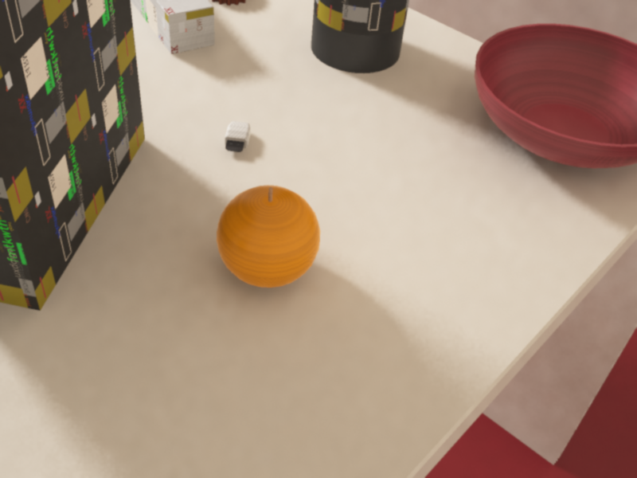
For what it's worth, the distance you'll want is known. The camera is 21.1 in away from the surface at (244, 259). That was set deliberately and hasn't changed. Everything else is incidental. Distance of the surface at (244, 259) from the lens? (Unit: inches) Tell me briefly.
The range from the camera to the surface at (244, 259) is 21.1 in.
